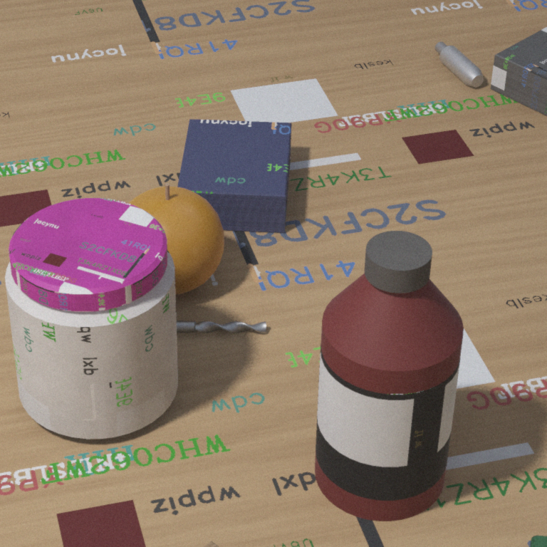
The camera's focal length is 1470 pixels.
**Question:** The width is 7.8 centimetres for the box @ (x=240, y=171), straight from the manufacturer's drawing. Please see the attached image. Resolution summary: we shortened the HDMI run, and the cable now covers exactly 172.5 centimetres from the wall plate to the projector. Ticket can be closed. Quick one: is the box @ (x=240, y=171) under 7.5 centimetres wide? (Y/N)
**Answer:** N

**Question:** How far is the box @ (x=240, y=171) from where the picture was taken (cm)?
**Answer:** 105.3 centimetres

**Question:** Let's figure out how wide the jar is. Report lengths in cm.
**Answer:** 9.7 centimetres

